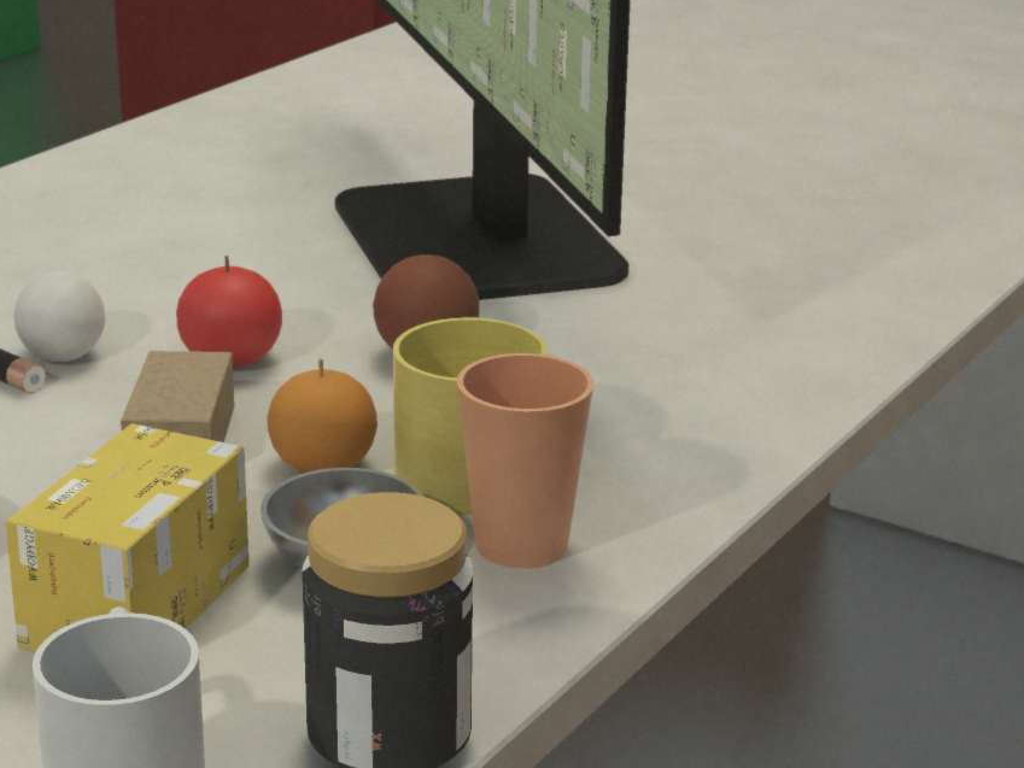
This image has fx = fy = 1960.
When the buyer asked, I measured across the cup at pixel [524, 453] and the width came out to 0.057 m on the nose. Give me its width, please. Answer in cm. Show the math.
True span = 5.7 cm, as given
So the width is 5.7 cm.
